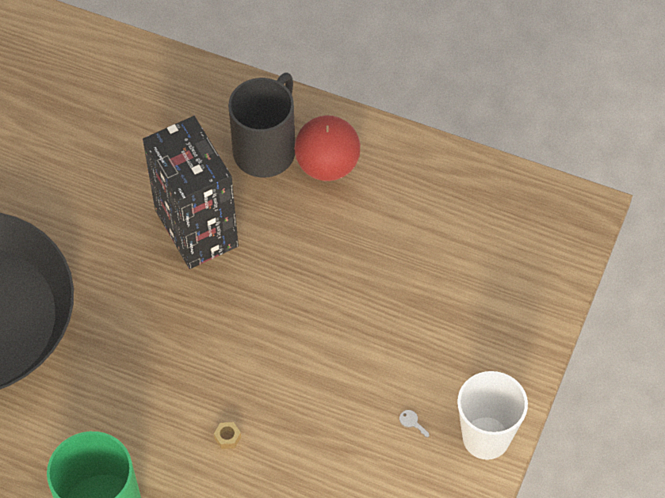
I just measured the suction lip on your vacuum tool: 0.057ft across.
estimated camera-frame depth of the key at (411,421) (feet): 6
